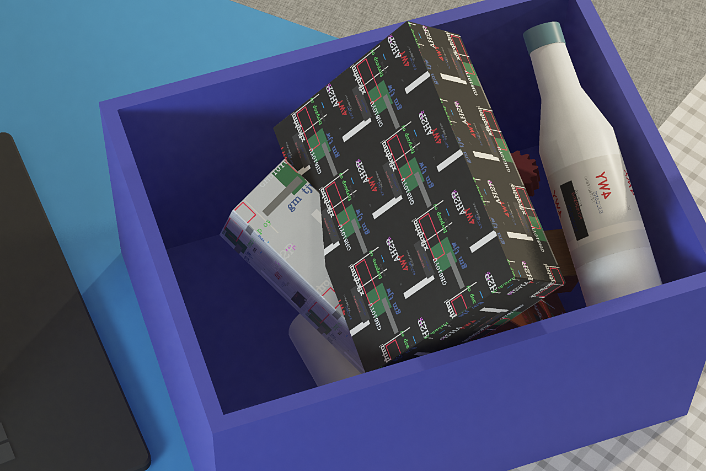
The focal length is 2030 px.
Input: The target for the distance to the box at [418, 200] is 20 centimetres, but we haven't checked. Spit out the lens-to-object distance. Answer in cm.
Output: Approx. 147 centimetres.
